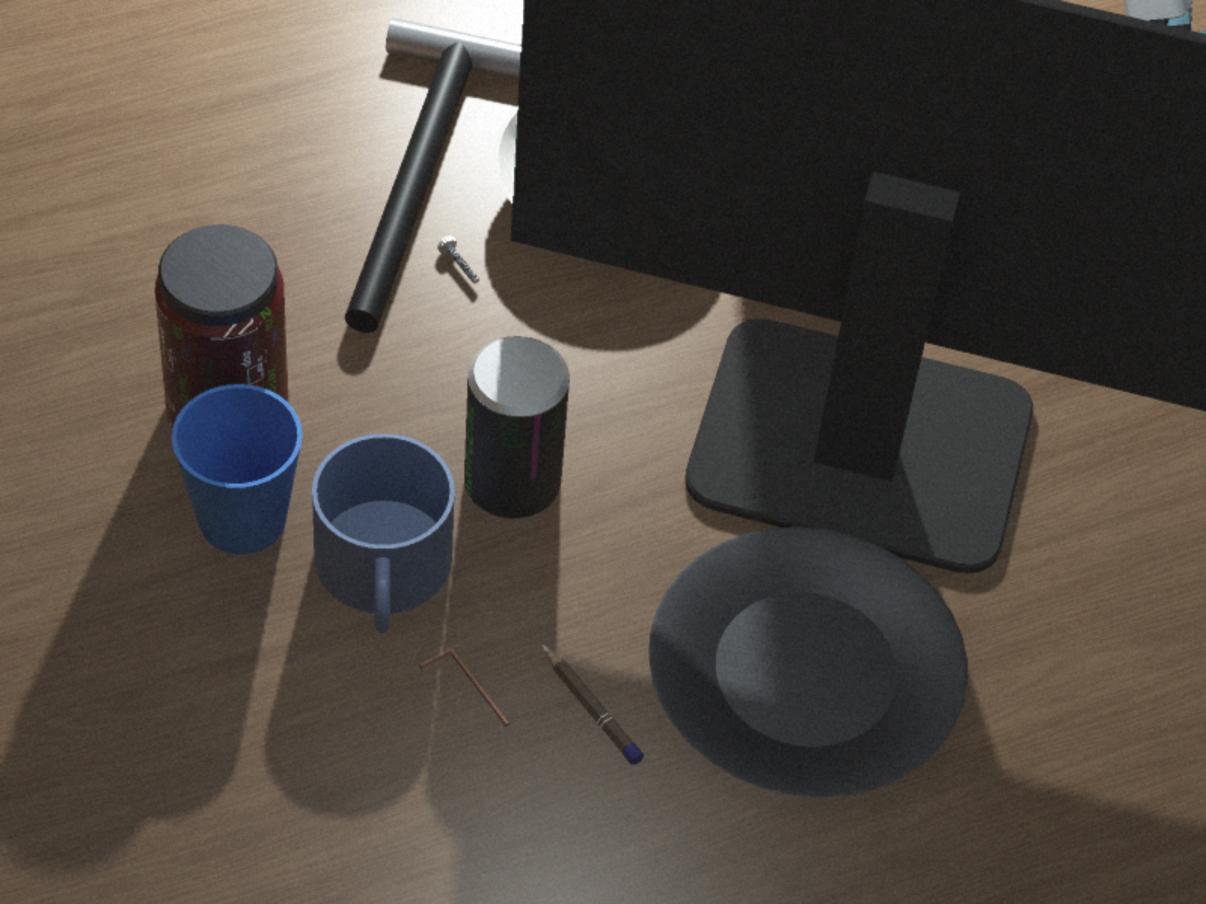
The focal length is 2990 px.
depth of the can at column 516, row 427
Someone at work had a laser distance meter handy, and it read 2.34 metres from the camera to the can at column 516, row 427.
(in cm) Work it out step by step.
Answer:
Distance ≈ 234.0 cm (from the question)
No estimate is needed, so the answer is 234.0 cm.
